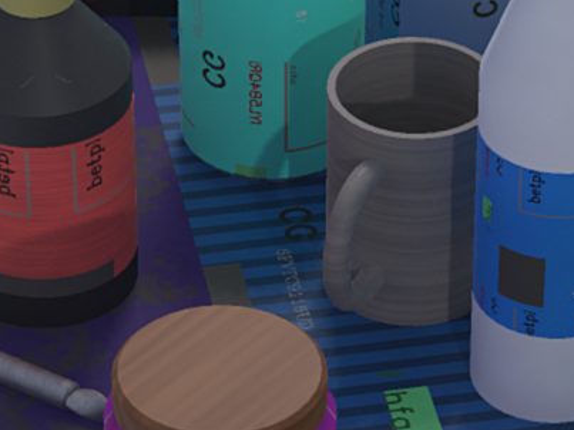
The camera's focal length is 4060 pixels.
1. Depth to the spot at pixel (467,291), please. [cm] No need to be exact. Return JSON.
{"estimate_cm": 155}
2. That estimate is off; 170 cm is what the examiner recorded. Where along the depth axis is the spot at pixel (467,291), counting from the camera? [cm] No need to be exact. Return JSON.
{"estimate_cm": 170}
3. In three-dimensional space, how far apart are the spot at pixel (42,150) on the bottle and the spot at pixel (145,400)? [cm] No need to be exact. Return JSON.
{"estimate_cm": 21}
